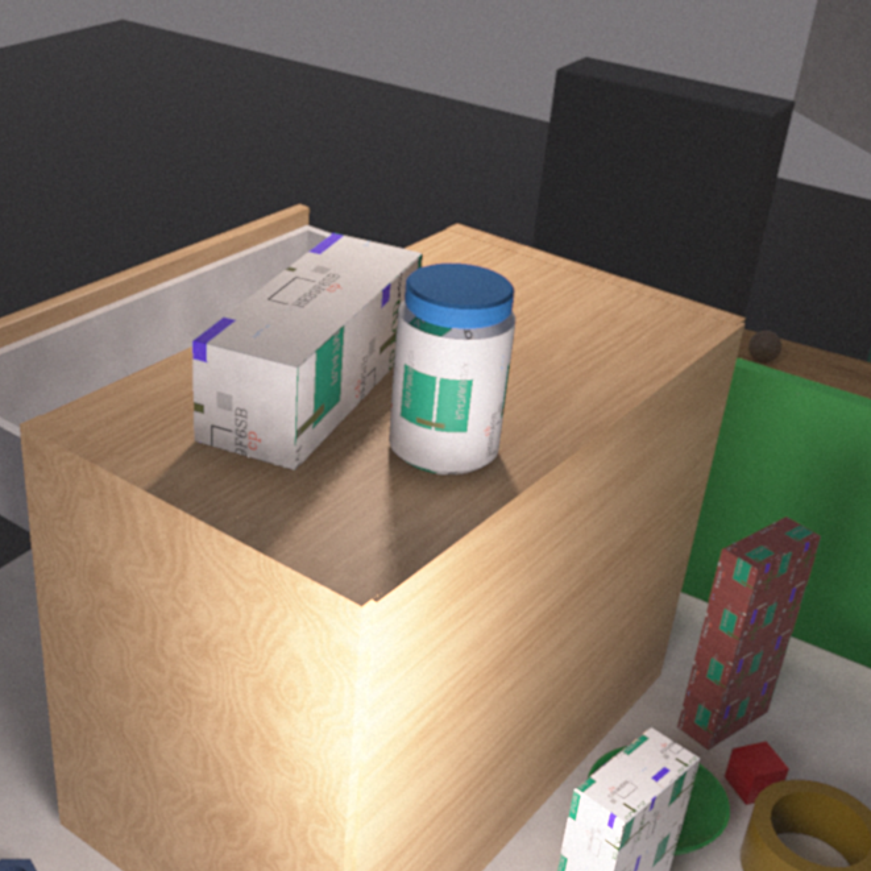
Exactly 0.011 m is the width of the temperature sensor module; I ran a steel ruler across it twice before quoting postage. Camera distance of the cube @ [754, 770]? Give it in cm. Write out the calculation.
True size ≈ 4.5 cm
Opposite edges: (731, 785), (774, 752)
Apparent size = √((774 - 731)² + (785 - 752)²) = 54 px
Focal length ≈ 1270 px
Depth = focal length · true size / apparent size = 1270 · 4.5 / 54 = 105.8 cm
